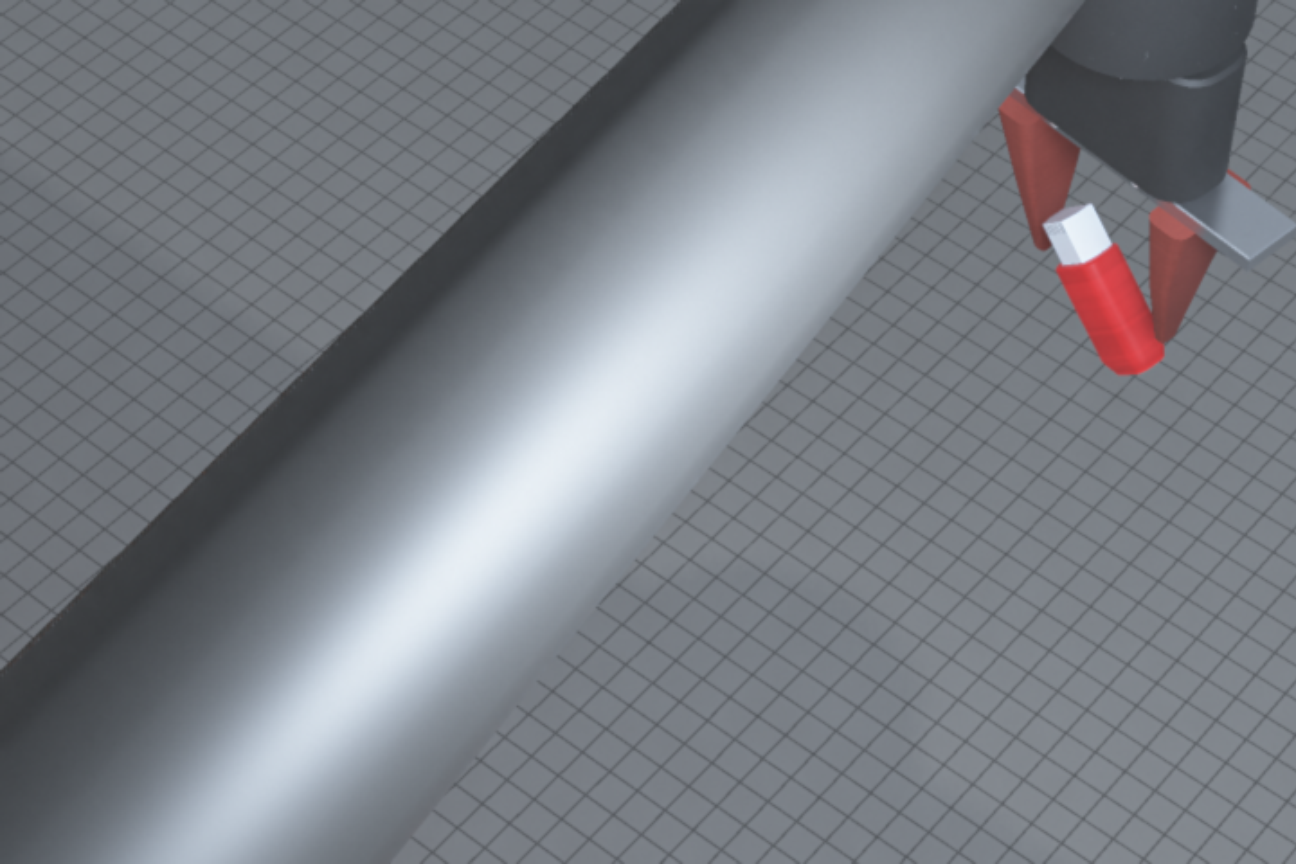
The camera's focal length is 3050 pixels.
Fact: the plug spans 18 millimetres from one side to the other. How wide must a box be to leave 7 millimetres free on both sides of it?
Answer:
That comes to 32 millimetres.
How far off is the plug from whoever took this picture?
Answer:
The z-distance from the camera to the plug is 812 millimetres.
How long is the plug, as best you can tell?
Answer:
Along its longest axis, the plug measures 49 millimetres.
